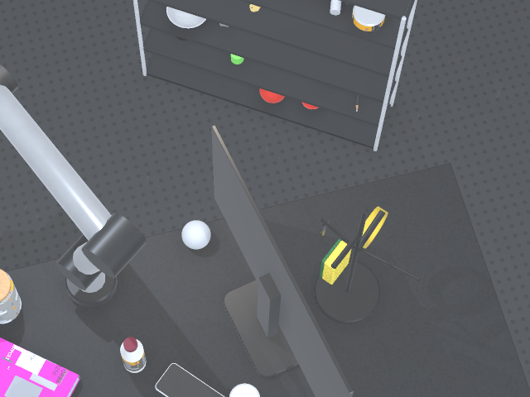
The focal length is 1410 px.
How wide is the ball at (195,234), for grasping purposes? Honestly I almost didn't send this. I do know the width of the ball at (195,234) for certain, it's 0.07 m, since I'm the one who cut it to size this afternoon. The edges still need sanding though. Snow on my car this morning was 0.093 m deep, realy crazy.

0.07 m wide.

